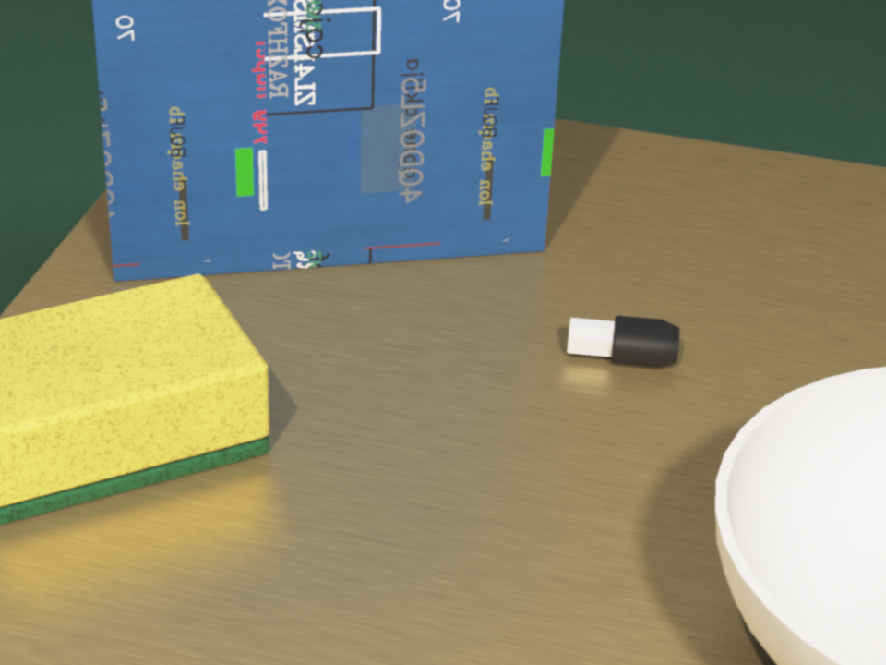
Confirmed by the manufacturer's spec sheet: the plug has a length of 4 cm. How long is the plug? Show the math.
Real span ≈ 4.0 cm (from the question)
No estimate is needed, so the answer is 4.0 cm.
